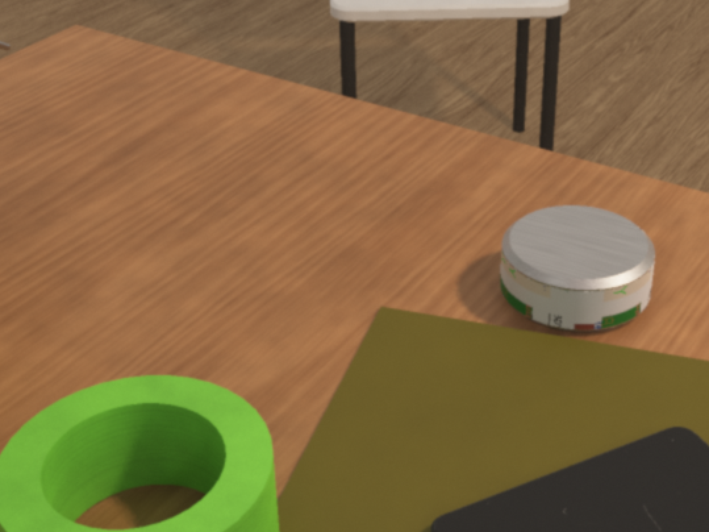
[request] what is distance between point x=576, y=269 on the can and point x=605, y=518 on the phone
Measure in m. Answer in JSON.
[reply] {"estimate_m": 0.16}
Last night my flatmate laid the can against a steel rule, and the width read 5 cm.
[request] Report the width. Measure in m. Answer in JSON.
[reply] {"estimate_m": 0.05}
